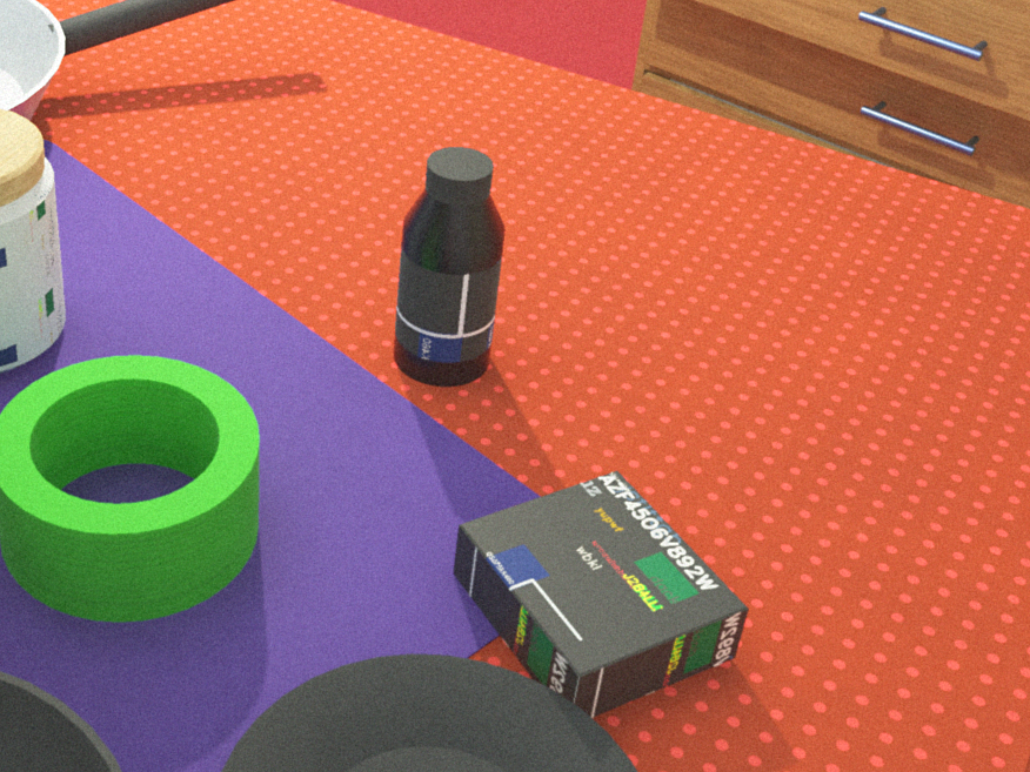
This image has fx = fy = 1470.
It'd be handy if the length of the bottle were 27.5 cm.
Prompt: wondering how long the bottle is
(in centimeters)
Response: 11.6 cm.

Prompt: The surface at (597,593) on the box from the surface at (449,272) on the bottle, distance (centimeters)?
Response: 17 cm.

